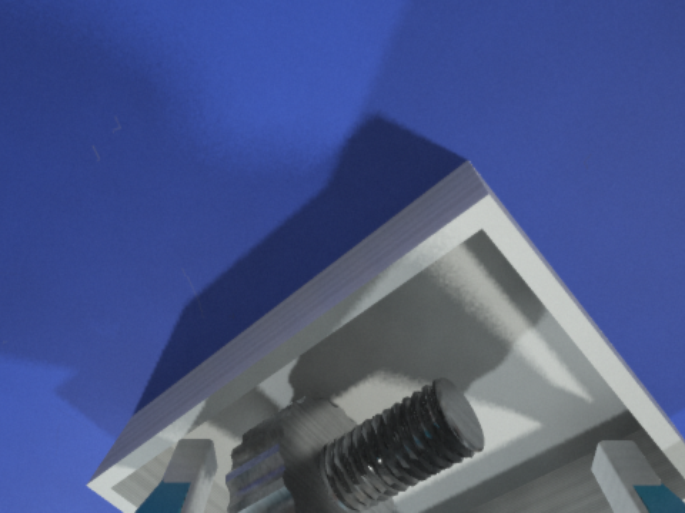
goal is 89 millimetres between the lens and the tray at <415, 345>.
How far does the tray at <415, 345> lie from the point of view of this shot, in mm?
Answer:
112 millimetres
